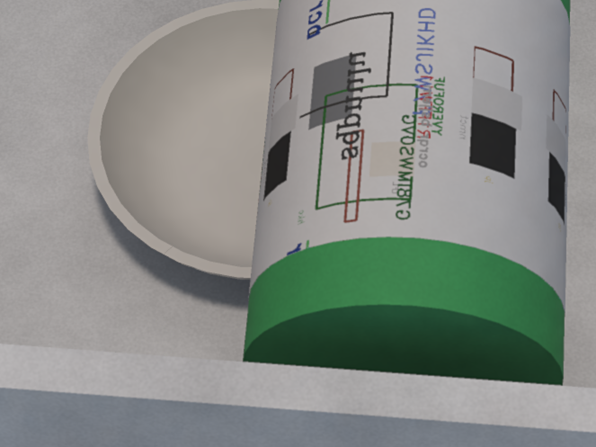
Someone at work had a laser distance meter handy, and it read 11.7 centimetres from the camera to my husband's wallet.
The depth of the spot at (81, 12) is 53.4 centimetres.
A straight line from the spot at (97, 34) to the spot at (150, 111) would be 3.9 centimetres long.
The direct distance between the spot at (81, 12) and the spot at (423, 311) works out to 18.6 centimetres.
